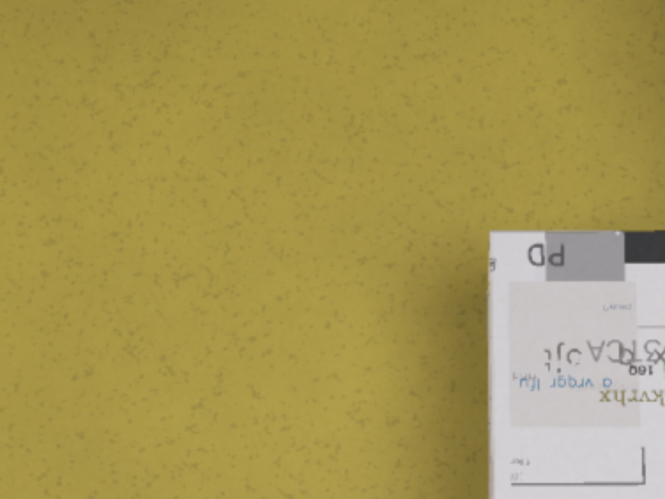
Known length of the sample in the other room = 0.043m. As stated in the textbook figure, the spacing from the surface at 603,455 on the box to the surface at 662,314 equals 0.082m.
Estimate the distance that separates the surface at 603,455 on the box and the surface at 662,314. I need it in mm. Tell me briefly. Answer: Straight-line distance, the surface at 603,455 on the box to the surface at 662,314: 82 millimetres.
